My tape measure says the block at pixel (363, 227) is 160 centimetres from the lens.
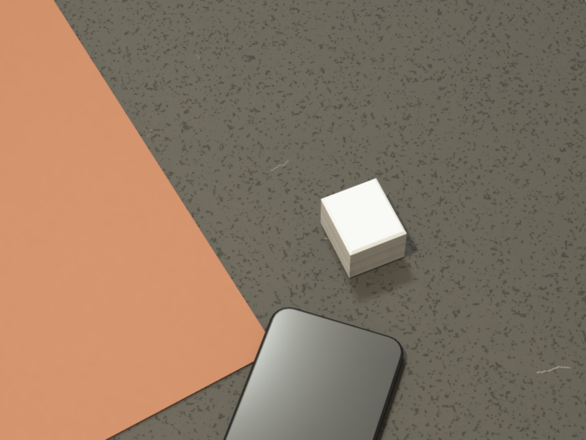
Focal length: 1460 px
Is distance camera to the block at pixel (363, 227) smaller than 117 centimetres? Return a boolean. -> false
